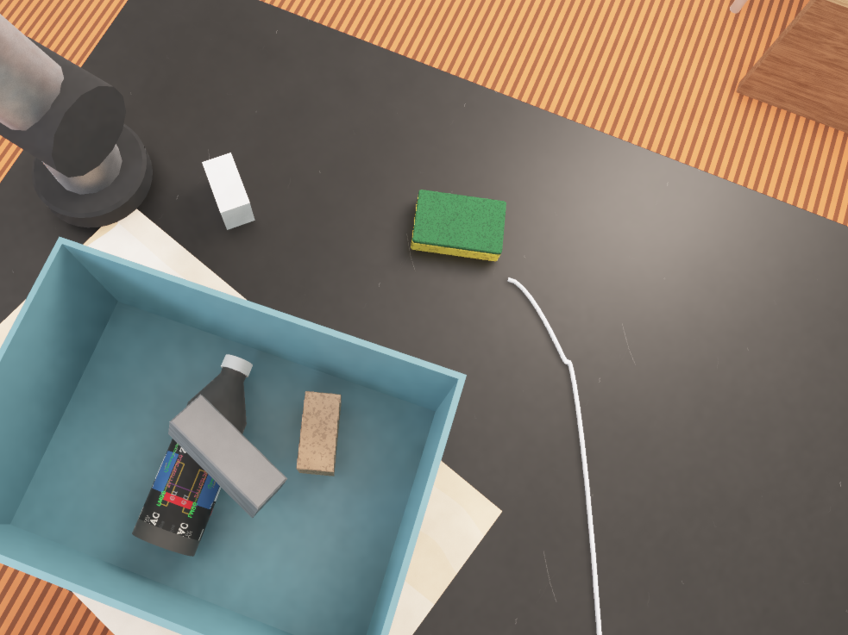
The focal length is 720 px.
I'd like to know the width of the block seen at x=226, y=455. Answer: about 0.044 m
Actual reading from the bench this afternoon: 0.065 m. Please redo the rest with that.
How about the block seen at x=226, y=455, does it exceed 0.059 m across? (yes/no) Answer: yes
